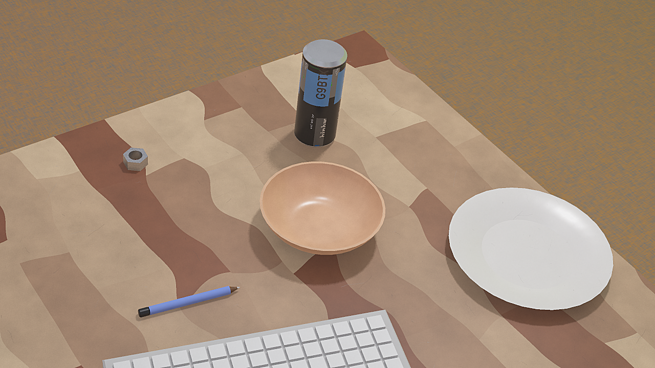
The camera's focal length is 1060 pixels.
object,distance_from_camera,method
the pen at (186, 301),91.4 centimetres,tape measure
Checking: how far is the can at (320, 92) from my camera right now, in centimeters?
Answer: 103.1
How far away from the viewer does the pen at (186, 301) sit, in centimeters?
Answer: 91.4
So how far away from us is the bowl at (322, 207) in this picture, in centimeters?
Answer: 101.8
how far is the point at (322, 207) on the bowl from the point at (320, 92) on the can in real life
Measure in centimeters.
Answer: 11.2
